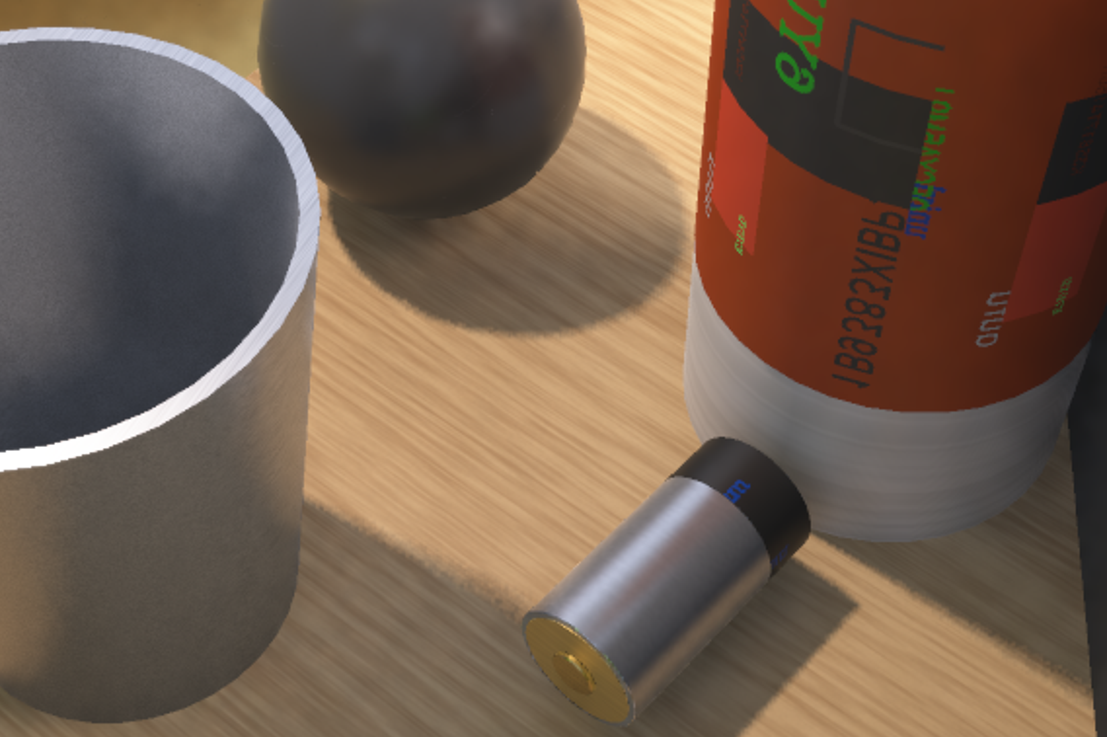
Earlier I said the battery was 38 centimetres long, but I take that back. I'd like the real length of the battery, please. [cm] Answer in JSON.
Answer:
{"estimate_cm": 5}
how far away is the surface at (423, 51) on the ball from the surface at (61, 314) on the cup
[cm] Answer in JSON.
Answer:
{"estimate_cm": 8}
